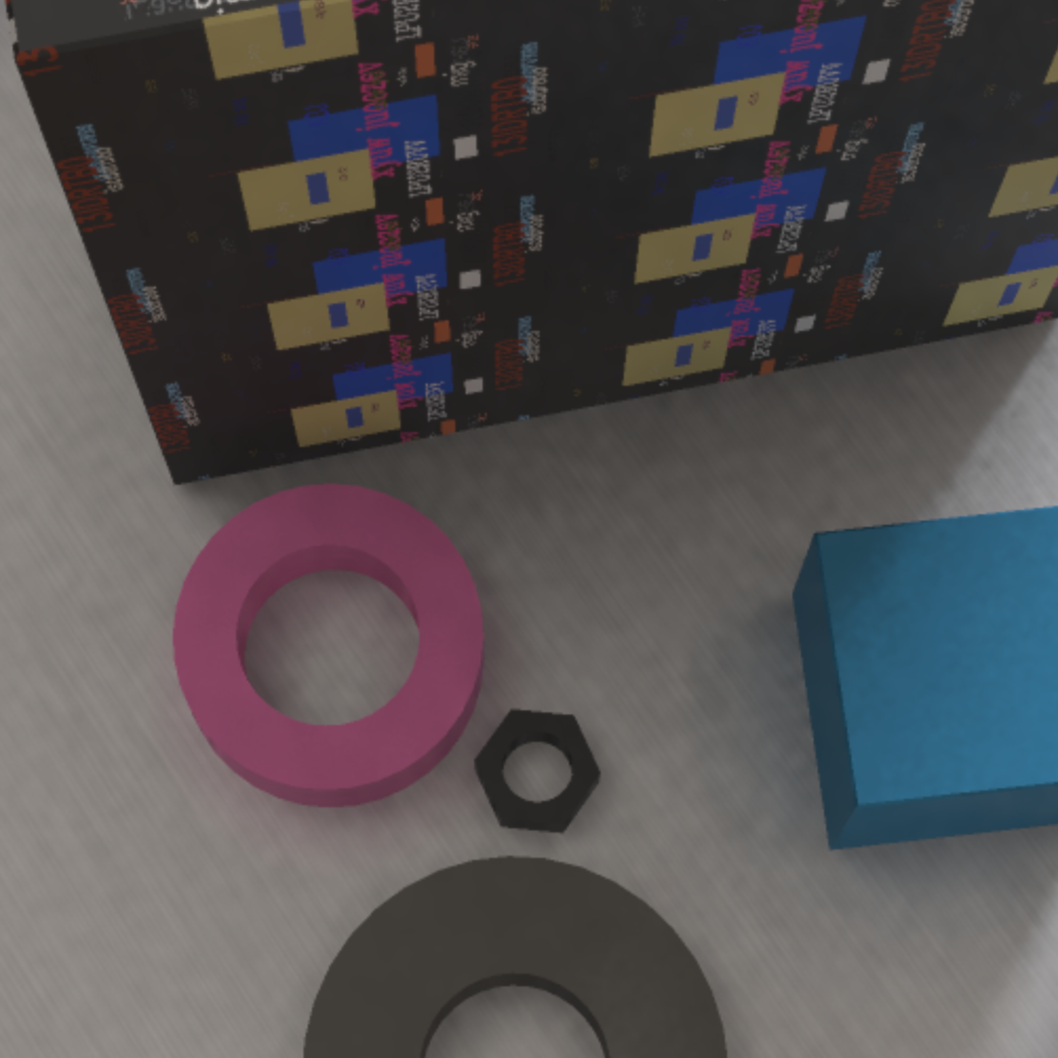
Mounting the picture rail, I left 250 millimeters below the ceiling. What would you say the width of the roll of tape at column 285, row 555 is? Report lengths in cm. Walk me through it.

Depth ≈ 57.2 cm
Edges: (173, 644), (483, 644)
Size in pixels = 483 - 173 = 310 px
Focal length ≈ 3290 px
Actual size = depth * size in pixels / focal length = 57.2 * 310 / 3290 = 5.4 cm
